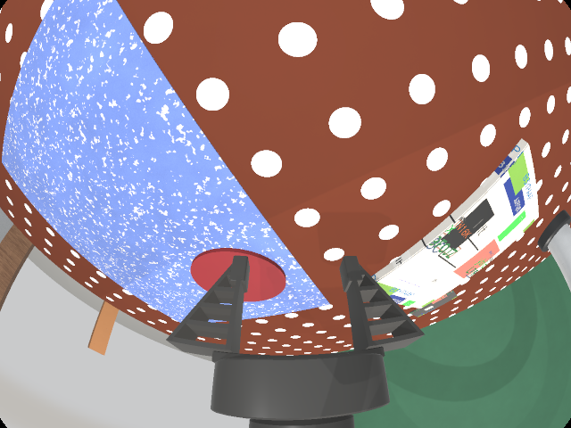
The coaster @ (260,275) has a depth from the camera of 201 millimeters.
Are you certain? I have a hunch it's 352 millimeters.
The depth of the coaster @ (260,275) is 201 millimeters.
